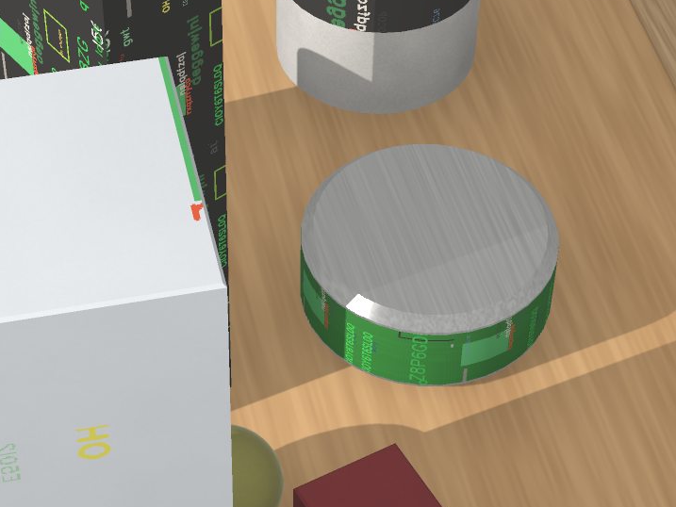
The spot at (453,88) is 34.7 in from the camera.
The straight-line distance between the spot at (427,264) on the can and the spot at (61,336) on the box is 11.4 in.
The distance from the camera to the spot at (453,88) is 34.7 in.
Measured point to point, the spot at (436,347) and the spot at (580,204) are 4.7 in apart.
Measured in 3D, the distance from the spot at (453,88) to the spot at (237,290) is 5.7 in.
